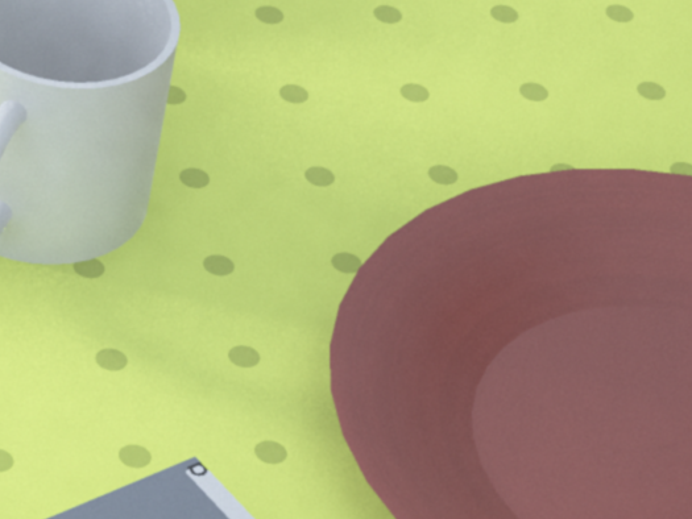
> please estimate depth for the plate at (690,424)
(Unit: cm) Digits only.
145
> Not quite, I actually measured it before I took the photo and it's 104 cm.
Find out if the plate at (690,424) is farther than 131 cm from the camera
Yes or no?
No.
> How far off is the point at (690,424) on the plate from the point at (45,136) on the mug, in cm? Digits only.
18
